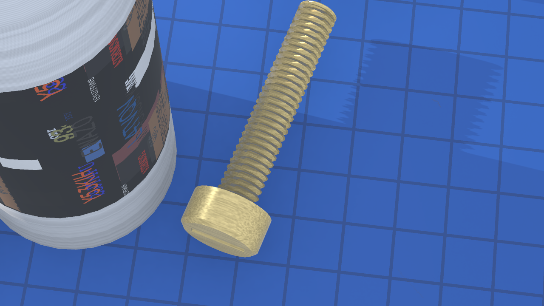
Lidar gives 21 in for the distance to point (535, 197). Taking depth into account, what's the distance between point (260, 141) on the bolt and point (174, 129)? I get 1.6 in.
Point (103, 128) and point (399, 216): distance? Straight line: 6.4 in.
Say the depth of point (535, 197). Depth: 21 in.
